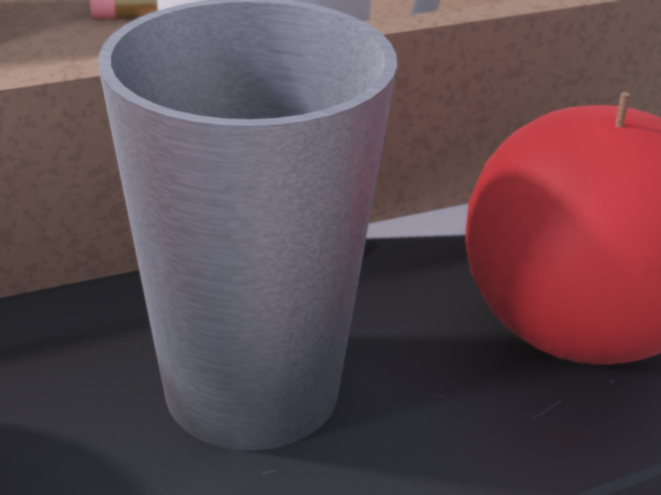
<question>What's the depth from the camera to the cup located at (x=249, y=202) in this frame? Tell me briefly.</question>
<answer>Around 278 millimetres.</answer>
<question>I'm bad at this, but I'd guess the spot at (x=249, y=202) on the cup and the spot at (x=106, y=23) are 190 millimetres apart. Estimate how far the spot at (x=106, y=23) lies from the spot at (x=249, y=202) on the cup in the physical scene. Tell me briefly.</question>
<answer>Close to 320 millimetres.</answer>
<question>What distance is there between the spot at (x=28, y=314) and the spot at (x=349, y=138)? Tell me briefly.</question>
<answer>The distance is about 156 millimetres.</answer>
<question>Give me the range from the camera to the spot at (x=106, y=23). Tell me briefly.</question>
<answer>Looks like 570 millimetres.</answer>
